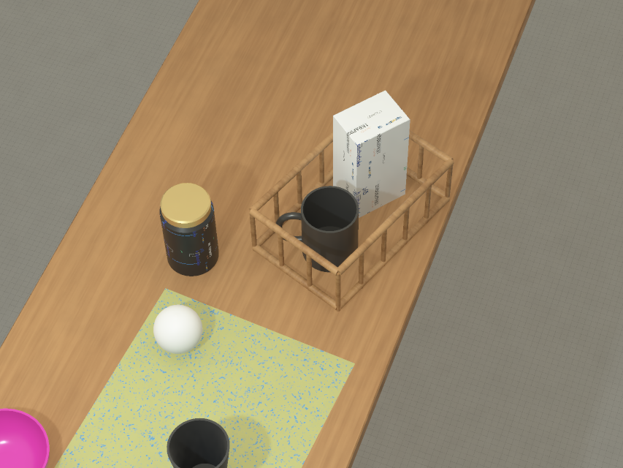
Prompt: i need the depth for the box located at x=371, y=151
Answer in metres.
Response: 2.02 m

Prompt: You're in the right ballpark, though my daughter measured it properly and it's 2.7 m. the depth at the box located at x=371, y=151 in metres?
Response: 2.7 m

